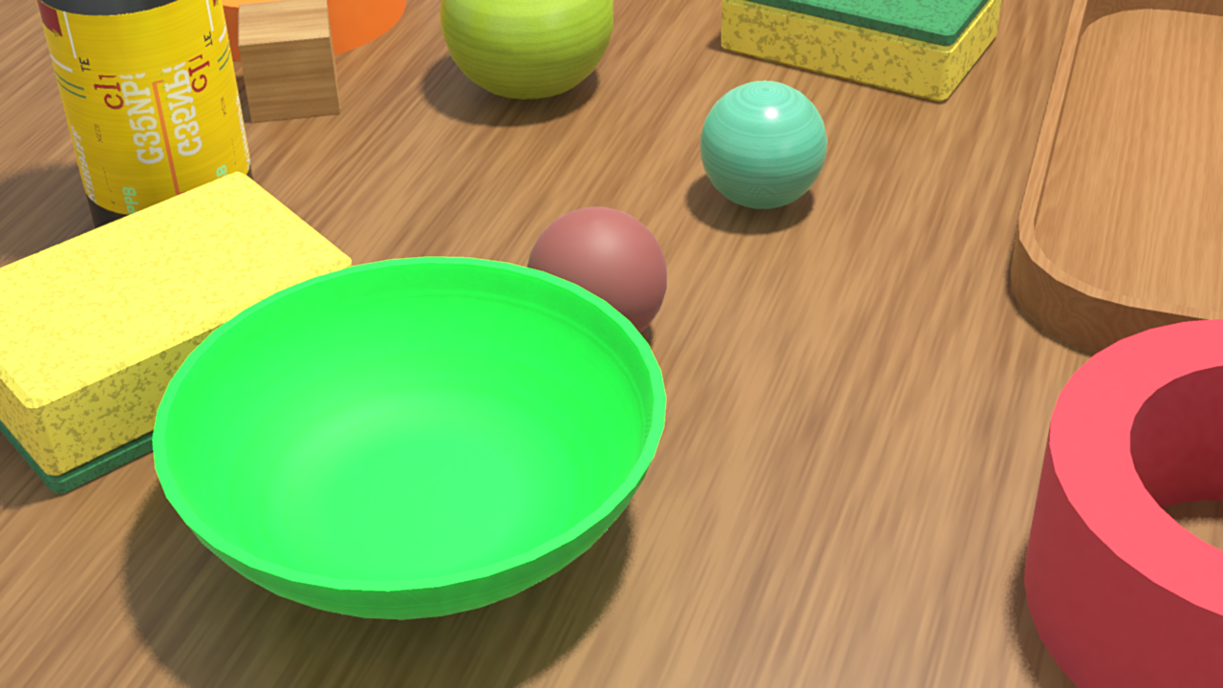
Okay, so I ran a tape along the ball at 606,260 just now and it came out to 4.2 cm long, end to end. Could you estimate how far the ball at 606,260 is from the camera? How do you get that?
True span = 4.2 cm (as stated)
Edges: (550, 224), (665, 291)
Span in the image = √((665 - 550)² + (291 - 224)²) = 133 px
Focal length ≈ 1690 px
Distance = focal length × true span / span in the image = 1690 × 4.2 / 133 = 53.4 cm
